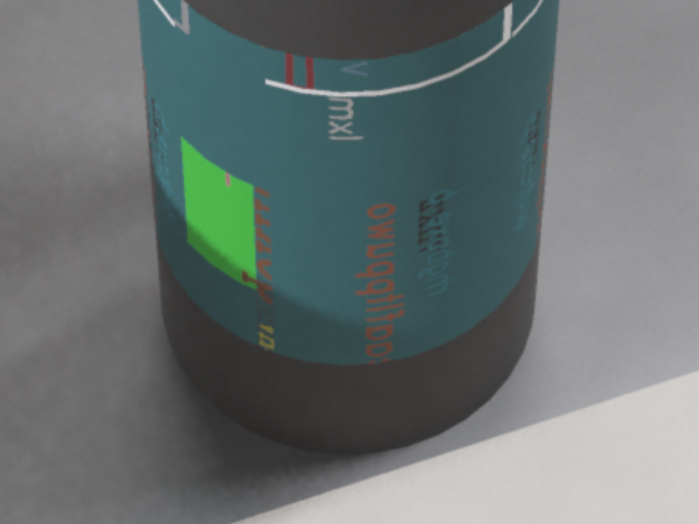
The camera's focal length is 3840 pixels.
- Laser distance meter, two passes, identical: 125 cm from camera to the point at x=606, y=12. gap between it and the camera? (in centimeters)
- 125 cm
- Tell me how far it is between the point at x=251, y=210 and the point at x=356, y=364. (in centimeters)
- about 8 cm
